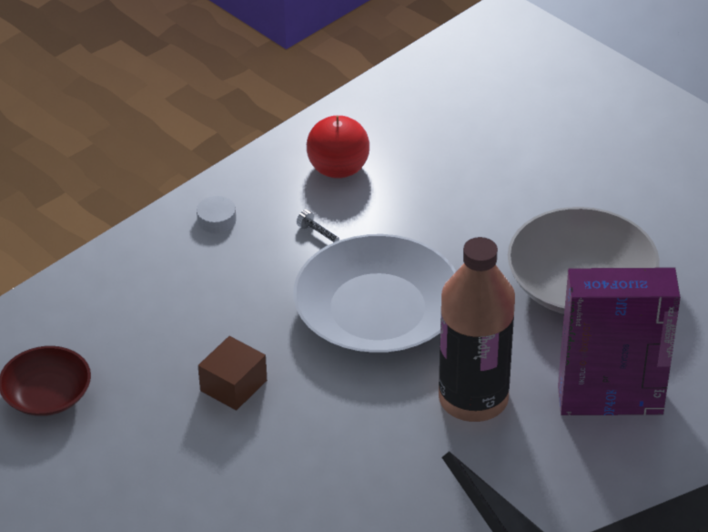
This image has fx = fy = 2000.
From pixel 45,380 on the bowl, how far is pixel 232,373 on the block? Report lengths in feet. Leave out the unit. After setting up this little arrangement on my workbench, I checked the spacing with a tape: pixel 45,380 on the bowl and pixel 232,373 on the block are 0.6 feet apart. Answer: 0.6
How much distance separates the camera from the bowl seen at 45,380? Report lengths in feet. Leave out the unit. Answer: 6.2
